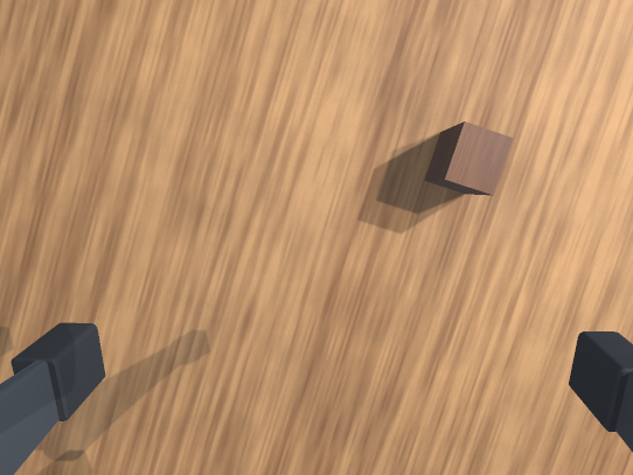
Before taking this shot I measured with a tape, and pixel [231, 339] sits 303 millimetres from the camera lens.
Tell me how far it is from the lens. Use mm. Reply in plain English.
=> The depth at pixel [231, 339] is 303 millimetres.
